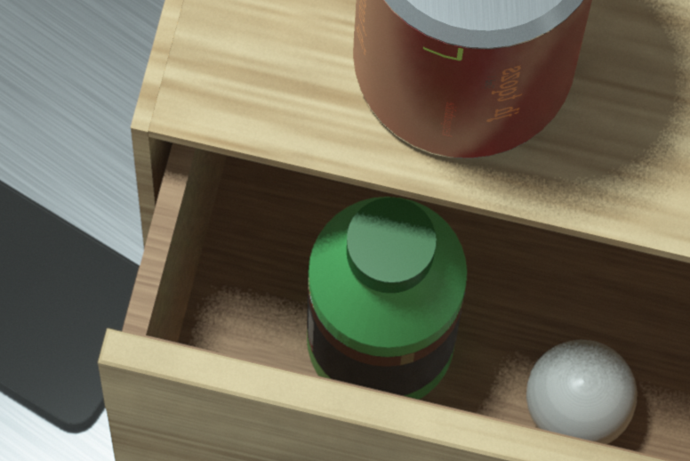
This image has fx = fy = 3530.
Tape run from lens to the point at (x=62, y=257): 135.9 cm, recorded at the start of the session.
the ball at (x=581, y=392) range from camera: 116.1 cm.
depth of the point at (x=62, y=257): 135.9 cm.
